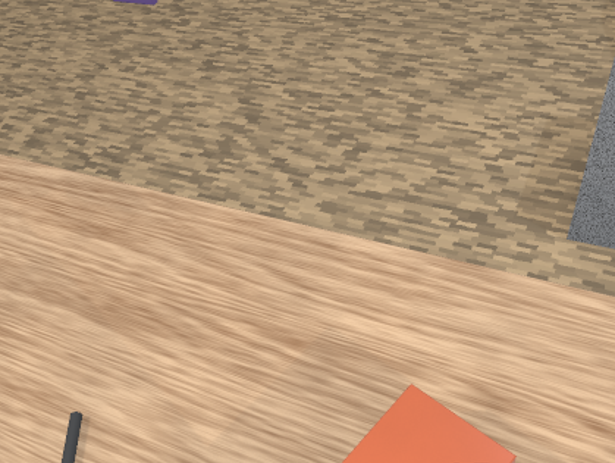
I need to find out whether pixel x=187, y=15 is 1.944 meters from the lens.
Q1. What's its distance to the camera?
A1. 2.633 meters

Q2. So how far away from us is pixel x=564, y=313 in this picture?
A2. 0.31 meters

